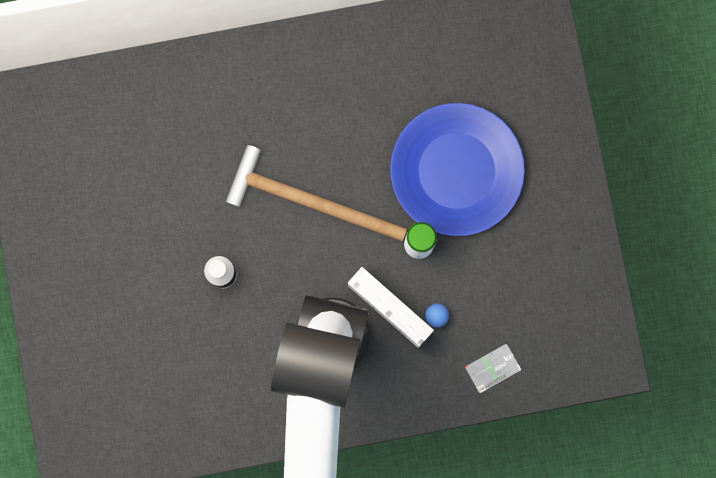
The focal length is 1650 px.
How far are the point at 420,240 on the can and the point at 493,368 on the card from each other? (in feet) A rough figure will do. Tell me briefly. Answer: Straight line: 1 ft.
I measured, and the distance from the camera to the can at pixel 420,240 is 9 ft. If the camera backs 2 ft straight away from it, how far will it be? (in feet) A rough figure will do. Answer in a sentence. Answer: That would be 11 ft.
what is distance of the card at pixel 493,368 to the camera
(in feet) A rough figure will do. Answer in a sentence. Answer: The depth is 9 ft.
